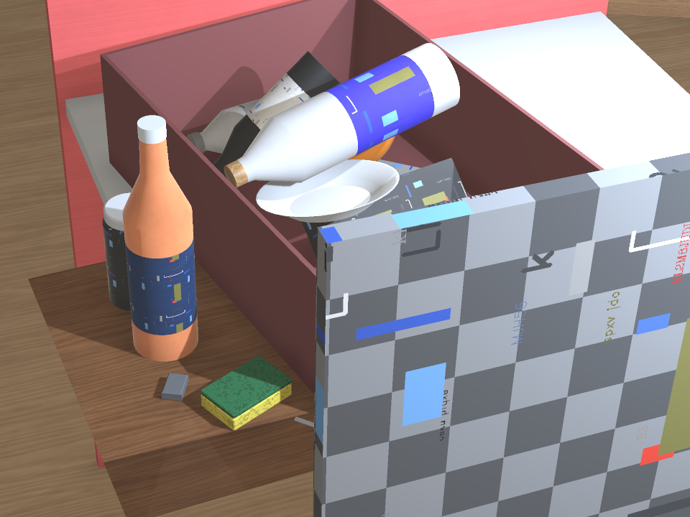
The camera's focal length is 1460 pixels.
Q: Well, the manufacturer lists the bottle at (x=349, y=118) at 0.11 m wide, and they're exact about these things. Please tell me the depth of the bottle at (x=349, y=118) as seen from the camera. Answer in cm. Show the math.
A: Real size: about 11.0 cm, as given
Edge pixels: (324, 91), (355, 154)
Size in pixels = sqrt((355 - 324)^2 + (154 - 91)^2) = 70 px
Distance = focal length * real size / size in pixels = 1460 * 11.0 / 70 = 229.4 cm
